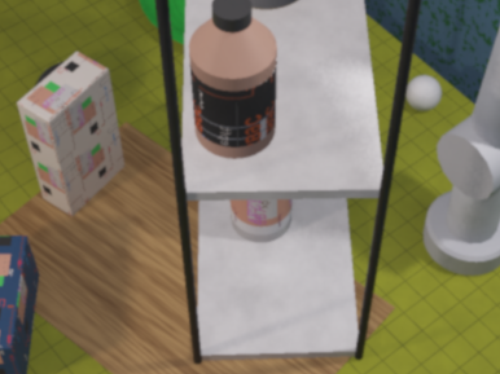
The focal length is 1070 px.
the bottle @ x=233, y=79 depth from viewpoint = 80.7 centimetres.
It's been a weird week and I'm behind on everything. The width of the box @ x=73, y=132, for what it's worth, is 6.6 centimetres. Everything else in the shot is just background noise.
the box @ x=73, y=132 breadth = 6.6 centimetres.
